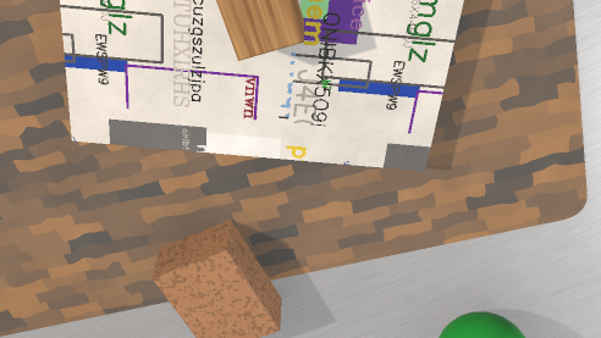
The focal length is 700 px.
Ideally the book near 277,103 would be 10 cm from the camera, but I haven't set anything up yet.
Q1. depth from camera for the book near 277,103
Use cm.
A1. 41 cm

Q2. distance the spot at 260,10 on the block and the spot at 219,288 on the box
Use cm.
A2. 20 cm

